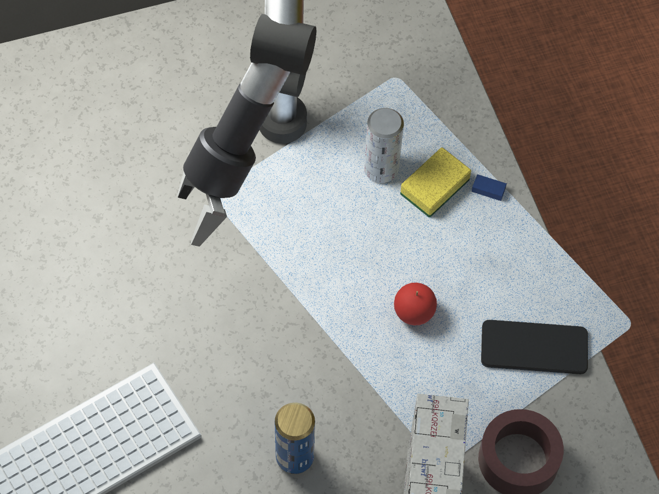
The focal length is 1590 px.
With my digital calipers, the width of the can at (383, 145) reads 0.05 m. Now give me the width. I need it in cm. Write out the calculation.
True span ≈ 5.0 cm (given)
No estimate is needed, so the answer is 5.0 cm.
